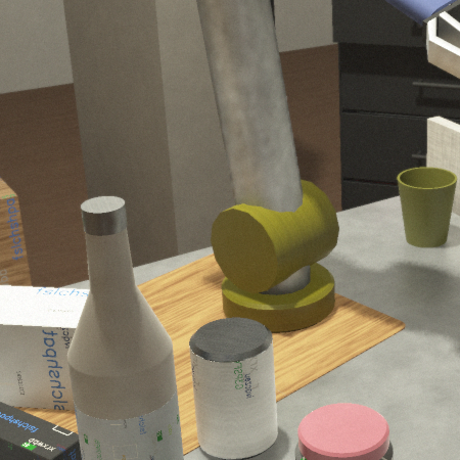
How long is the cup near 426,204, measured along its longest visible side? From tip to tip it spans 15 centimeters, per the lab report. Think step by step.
True size ≈ 15.0 cm, as given
So the length is 15.0 cm.
